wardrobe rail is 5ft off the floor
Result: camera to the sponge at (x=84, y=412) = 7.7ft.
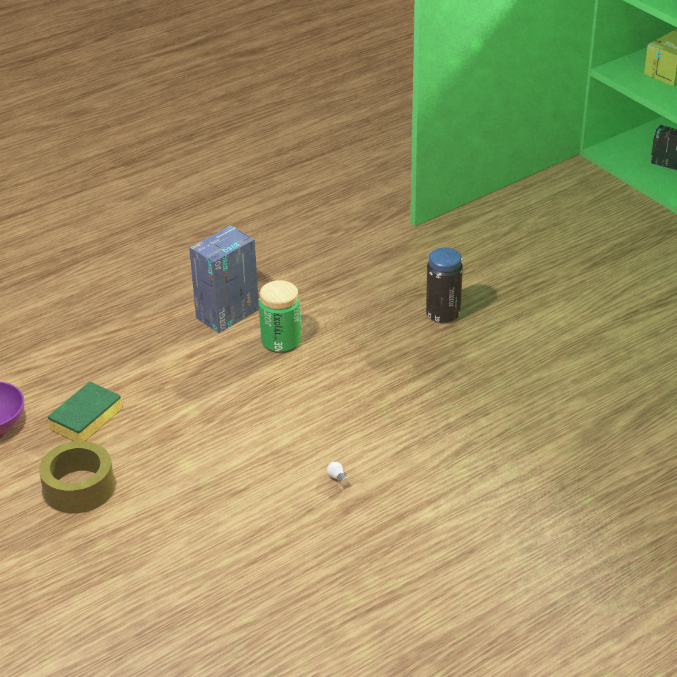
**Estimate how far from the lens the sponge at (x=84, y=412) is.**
The camera is 7.7ft from the sponge at (x=84, y=412).

